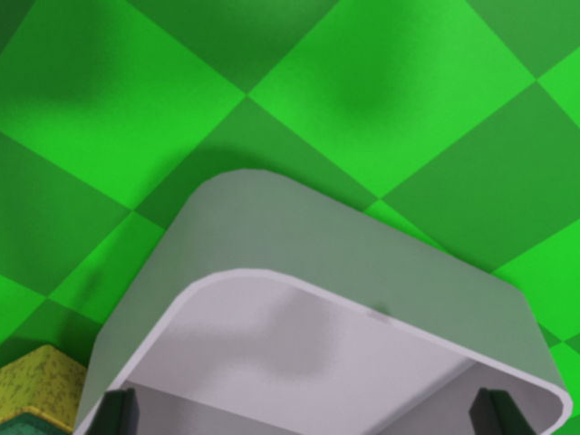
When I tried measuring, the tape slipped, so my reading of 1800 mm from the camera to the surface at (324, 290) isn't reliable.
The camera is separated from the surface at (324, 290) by 162 mm.
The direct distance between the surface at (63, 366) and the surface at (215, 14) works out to 161 mm.
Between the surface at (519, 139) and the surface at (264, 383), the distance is 148 mm.
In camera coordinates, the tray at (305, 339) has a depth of 242 mm.
